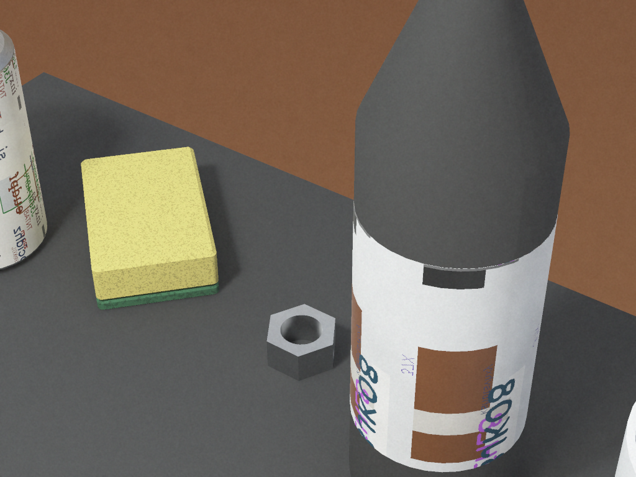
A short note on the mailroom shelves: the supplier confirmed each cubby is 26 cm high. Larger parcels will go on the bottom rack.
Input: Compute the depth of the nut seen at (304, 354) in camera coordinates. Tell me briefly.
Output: It's about 58.6 cm away.
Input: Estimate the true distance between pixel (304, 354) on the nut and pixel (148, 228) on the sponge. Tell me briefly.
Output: Around 11.6 cm.
